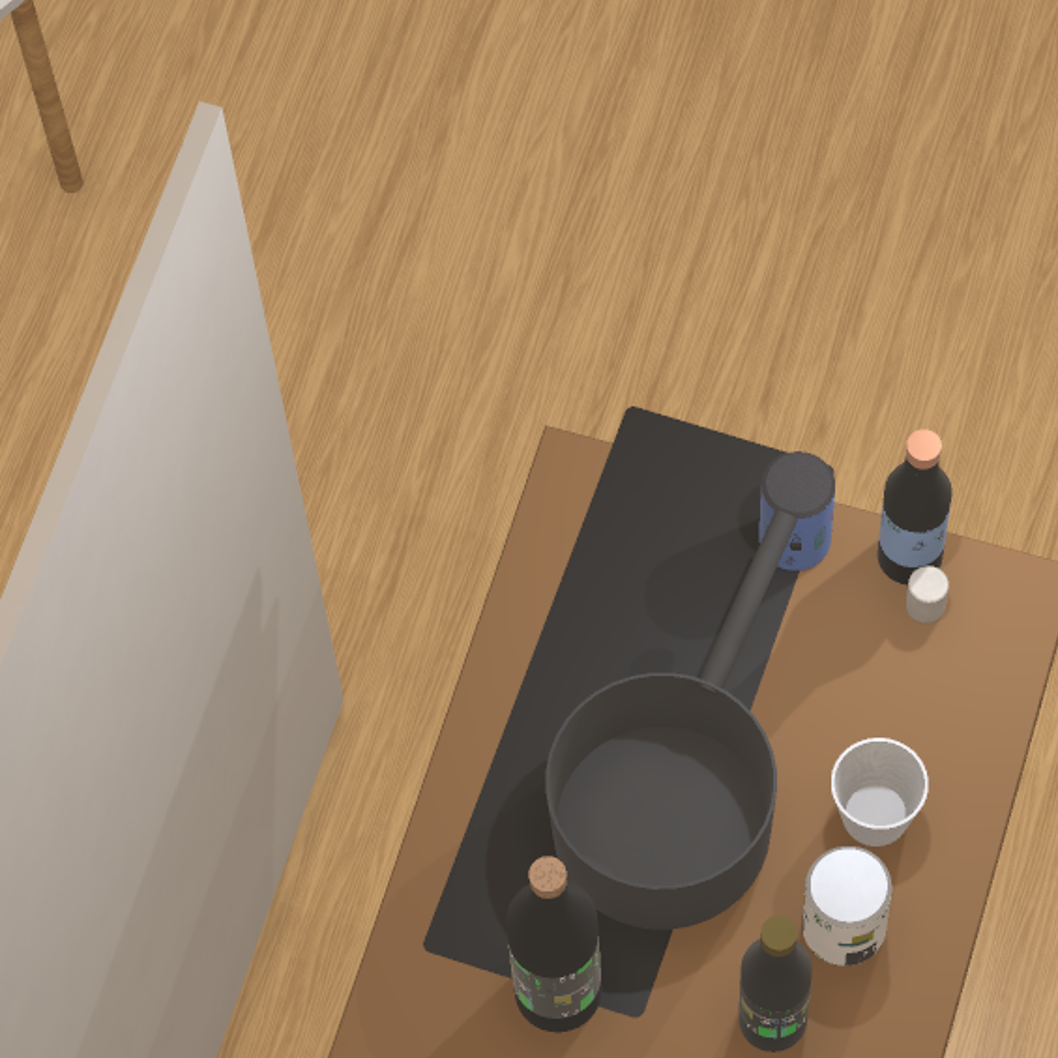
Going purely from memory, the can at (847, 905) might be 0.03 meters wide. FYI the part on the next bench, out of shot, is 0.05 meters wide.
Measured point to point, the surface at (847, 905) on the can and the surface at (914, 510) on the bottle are 0.36 meters apart.
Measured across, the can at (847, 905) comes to 0.07 meters.
